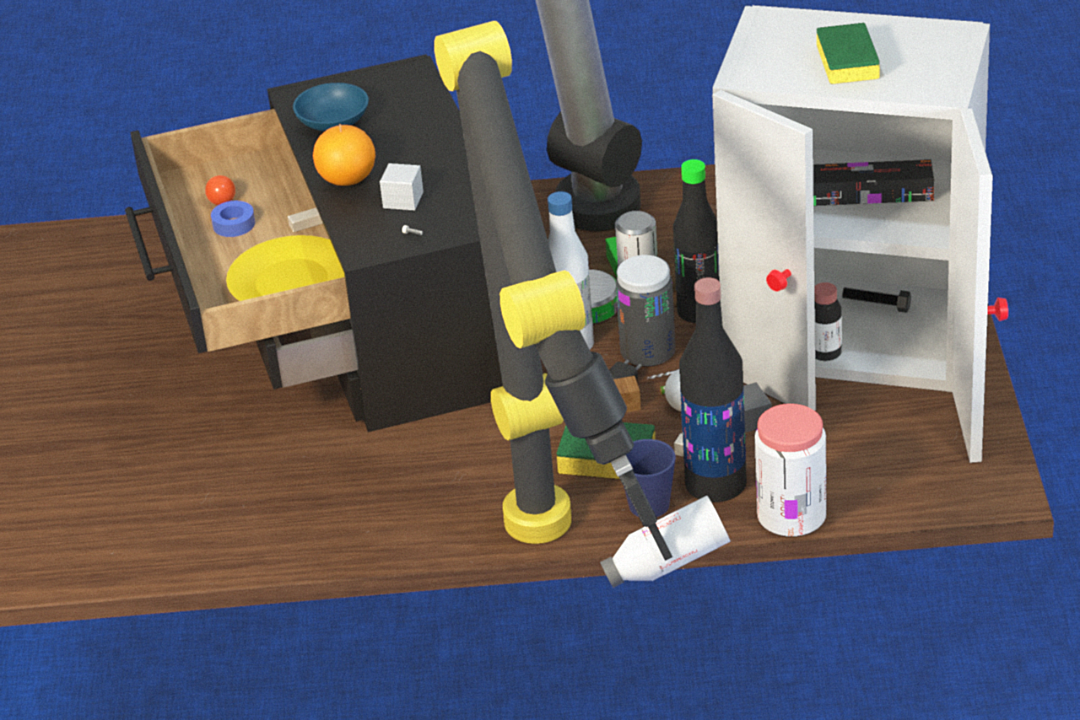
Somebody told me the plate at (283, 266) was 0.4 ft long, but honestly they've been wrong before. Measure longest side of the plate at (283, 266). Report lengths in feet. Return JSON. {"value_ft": 0.5}
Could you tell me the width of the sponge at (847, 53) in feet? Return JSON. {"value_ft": 0.2}
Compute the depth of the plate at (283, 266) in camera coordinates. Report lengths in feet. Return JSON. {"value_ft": 11.3}
